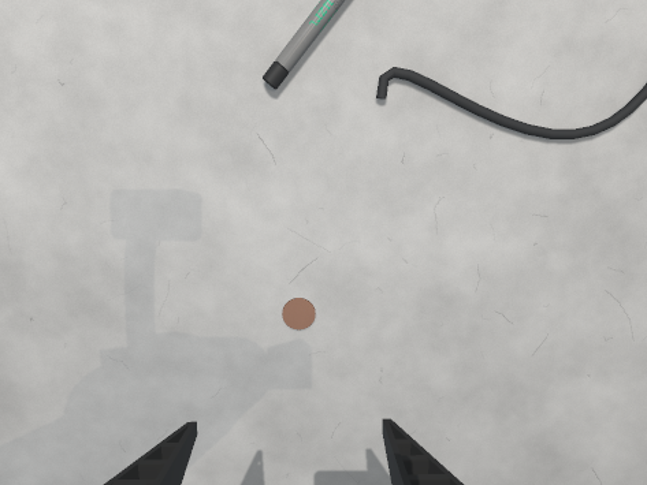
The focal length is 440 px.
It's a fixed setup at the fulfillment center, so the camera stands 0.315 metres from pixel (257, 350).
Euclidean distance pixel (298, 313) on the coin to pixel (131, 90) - 0.179 metres
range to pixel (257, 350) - 0.315 metres
